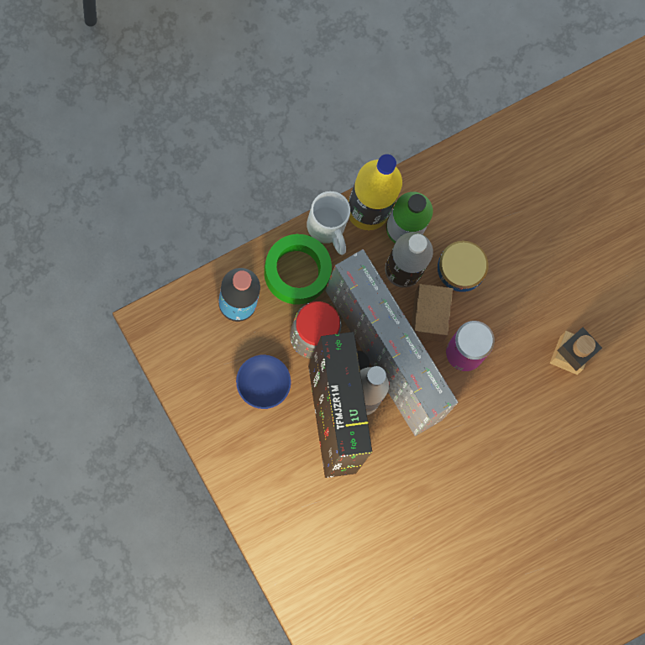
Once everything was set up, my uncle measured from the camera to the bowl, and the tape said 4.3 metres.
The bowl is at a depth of 4.3 metres.
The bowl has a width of 0.11 metres.
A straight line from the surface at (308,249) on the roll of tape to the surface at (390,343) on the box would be 0.33 metres long.
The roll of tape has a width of 0.13 metres.
